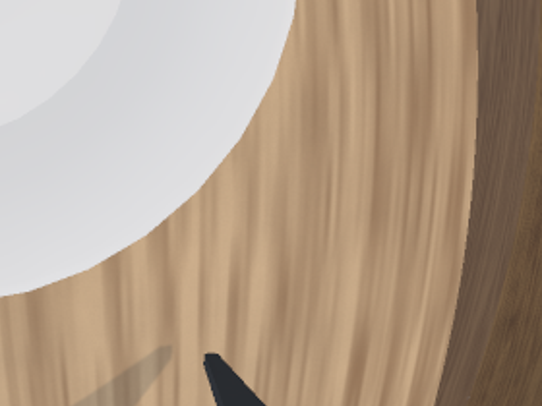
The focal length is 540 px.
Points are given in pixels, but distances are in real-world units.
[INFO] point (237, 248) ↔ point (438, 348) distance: 9.4 cm
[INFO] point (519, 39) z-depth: 18.4 cm
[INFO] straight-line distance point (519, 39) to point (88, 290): 17.4 cm
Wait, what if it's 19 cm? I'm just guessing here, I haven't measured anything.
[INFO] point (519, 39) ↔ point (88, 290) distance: 17.4 cm
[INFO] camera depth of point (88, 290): 15.5 cm
